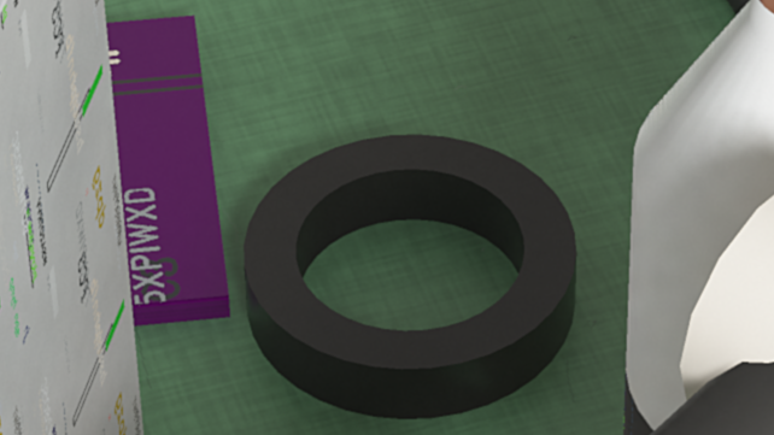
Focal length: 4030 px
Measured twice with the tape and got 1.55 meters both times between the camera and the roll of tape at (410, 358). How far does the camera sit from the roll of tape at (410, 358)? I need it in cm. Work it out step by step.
Distance ≈ 155.0 cm (as stated)
There's nothing to calculate: the depth is 155.0 cm.
